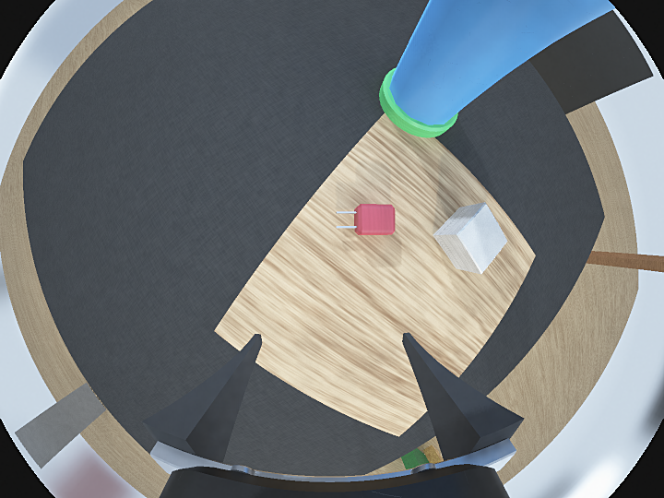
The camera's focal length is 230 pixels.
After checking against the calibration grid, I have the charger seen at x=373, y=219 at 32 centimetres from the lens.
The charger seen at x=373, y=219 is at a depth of 32 centimetres.
